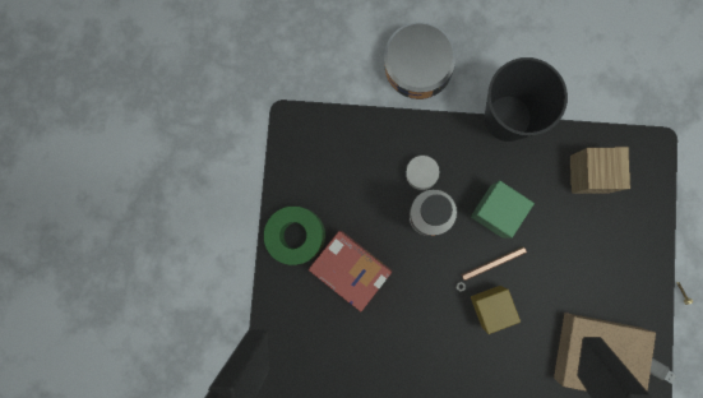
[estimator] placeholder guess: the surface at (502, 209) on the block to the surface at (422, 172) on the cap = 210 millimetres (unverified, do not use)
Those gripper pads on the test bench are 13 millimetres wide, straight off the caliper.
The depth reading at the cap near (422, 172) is 485 millimetres.
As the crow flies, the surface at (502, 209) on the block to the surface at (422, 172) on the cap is 101 millimetres.
